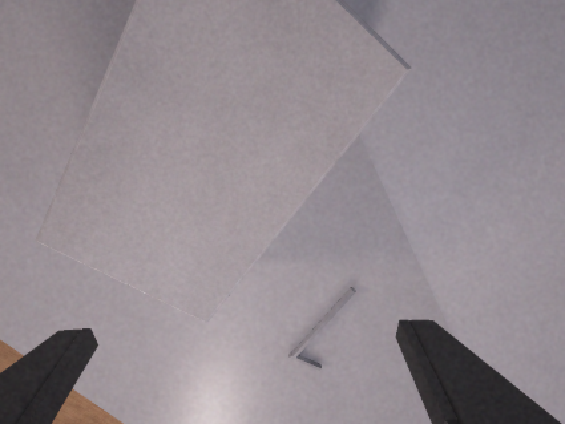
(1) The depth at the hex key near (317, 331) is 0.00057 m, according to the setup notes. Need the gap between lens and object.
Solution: I think there's been a mix-up: it looks like 0.175 m, not 0.00057 m.
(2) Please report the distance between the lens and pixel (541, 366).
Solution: around 0.203 m
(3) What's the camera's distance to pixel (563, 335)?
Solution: around 0.193 m
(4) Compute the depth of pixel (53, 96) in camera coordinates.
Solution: around 0.126 m
